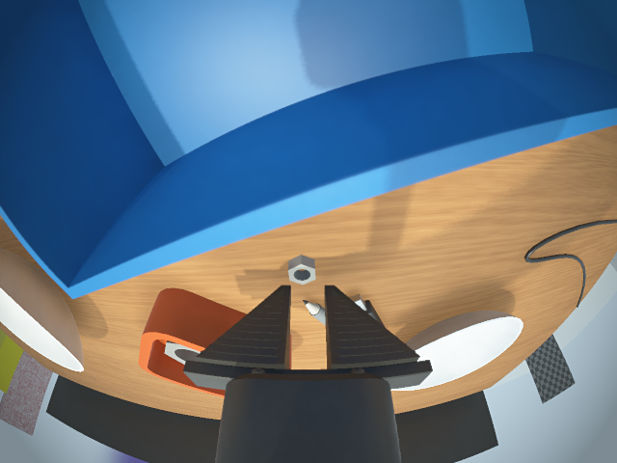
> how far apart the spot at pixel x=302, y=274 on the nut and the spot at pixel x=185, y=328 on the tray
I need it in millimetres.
~72 millimeters
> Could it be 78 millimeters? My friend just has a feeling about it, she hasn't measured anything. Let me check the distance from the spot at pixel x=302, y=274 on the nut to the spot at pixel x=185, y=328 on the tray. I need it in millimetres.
Around 72 millimeters, point to point.
